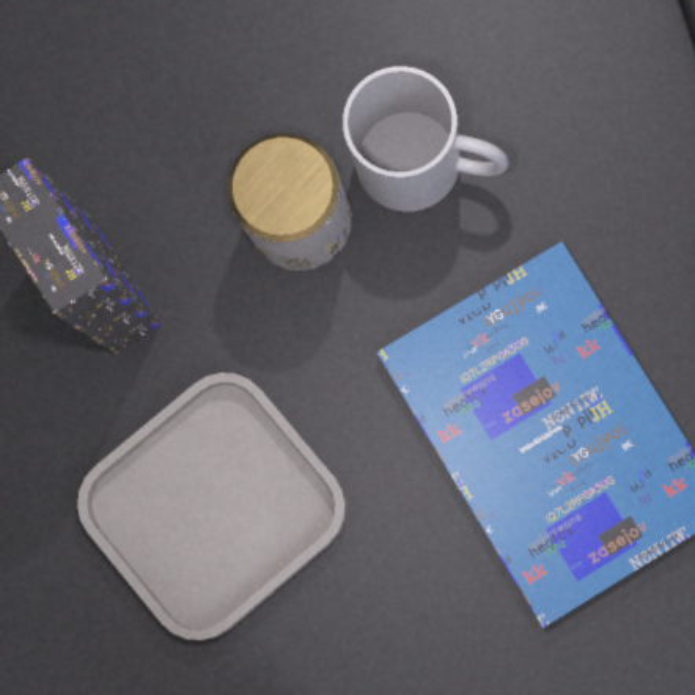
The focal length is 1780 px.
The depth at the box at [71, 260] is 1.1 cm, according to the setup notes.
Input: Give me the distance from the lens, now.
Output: 1.1 cm can't be right. It looks like about 1.1 m.
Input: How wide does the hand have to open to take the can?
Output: 0.07 m.
